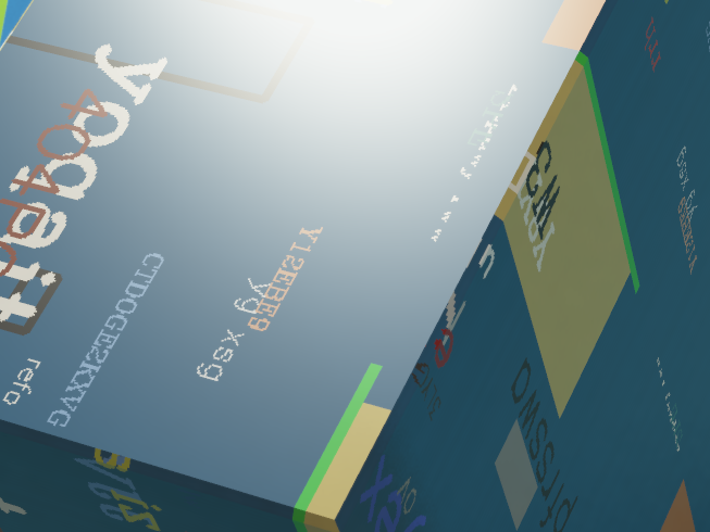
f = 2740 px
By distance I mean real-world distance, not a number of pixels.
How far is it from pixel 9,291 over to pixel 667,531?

About 10 cm.

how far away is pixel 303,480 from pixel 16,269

About 4 cm.

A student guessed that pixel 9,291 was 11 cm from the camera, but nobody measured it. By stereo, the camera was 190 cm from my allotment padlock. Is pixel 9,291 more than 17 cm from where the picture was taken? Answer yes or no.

Yes.

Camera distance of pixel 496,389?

About 26 cm.

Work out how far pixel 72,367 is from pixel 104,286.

About 1 cm.

